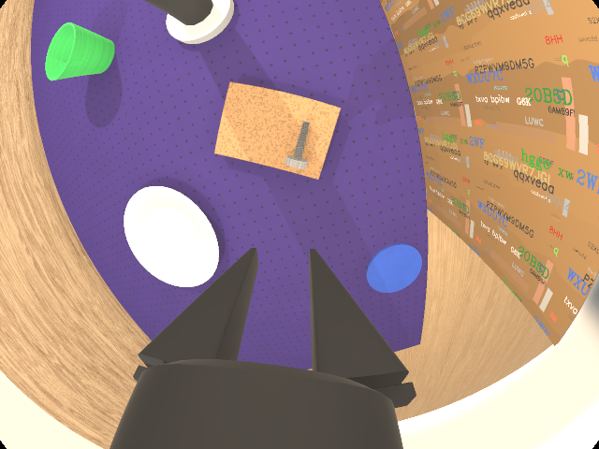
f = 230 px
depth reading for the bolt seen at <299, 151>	234mm.
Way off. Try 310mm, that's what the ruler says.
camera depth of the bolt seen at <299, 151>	310mm.
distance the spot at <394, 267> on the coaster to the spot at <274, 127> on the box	360mm.
